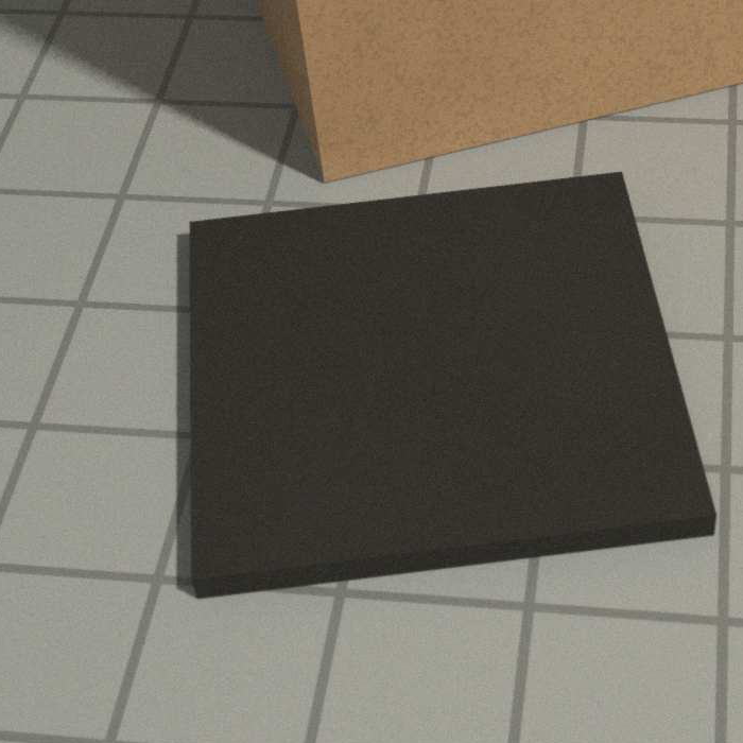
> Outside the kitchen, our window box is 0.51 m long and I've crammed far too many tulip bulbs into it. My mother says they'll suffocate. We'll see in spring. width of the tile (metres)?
It measures about 0.106 m.
